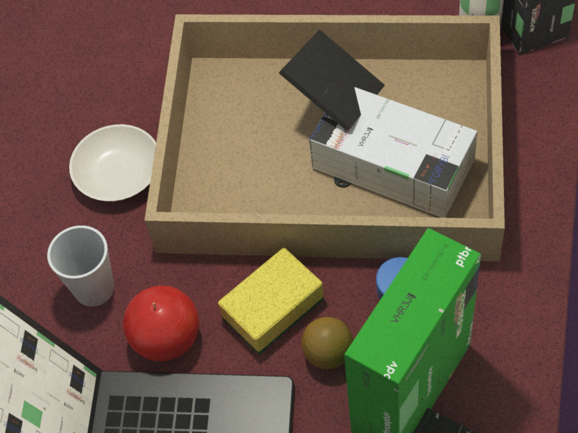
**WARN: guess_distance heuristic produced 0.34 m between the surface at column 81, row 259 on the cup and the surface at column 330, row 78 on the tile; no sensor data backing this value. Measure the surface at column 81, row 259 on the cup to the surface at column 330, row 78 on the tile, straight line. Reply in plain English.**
They're about 0.36 m apart.

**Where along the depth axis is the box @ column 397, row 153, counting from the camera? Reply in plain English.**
Depth: 1.4 m.

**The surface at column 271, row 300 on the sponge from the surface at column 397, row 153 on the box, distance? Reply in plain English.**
Around 0.23 m, point to point.

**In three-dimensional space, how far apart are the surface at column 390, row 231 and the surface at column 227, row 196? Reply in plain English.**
It's about 0.22 m.

